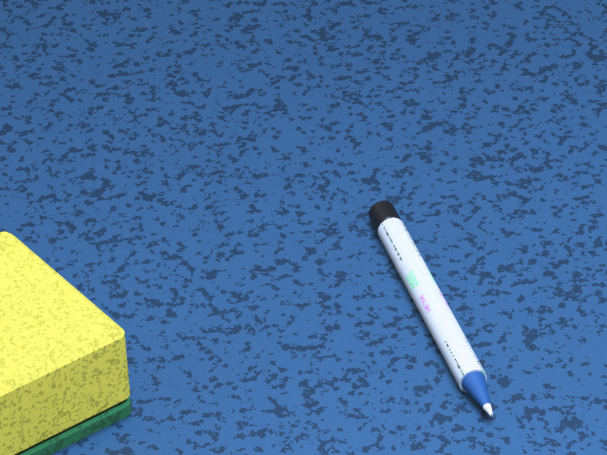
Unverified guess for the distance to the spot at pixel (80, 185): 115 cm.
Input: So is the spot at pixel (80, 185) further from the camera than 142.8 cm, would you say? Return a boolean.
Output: False
